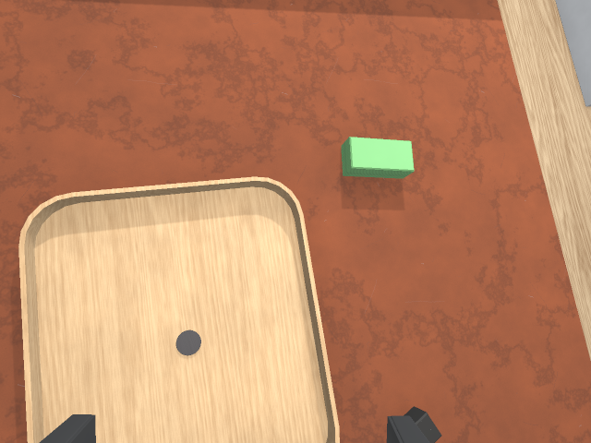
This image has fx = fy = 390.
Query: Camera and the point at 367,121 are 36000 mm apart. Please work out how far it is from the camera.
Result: 36000 mm can't be right. It looks like about 451 mm.
